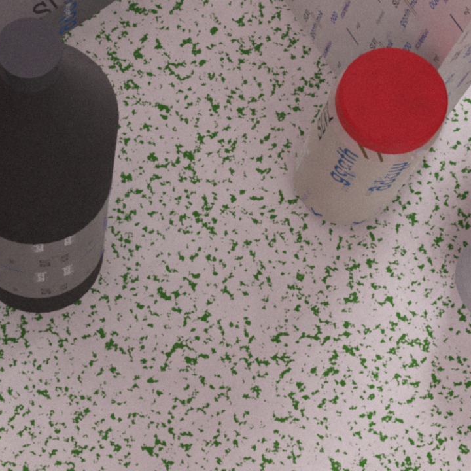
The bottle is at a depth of 61.8 cm.
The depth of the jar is 73.8 cm.
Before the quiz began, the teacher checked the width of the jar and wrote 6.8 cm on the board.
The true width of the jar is 6.8 cm.
